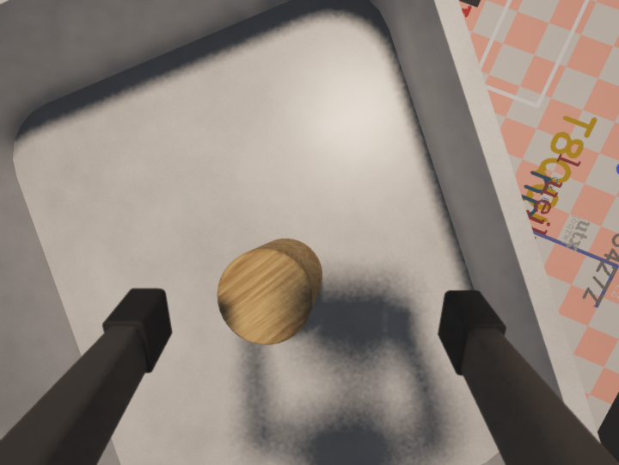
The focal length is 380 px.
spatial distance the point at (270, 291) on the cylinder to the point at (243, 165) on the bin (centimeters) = 8.6
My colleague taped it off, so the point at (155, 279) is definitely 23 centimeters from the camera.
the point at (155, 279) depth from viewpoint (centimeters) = 23
